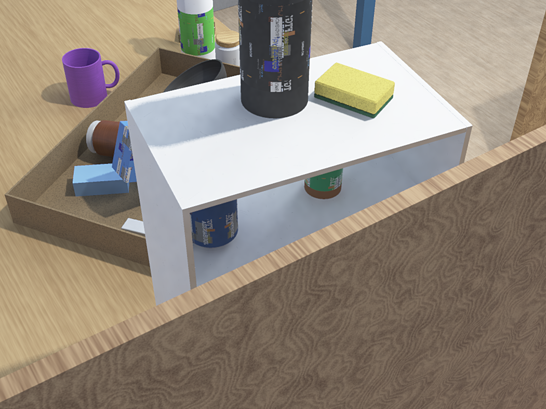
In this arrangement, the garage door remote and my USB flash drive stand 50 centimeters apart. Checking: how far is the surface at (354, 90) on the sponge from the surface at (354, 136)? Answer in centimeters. Roughly 6.9 centimeters.
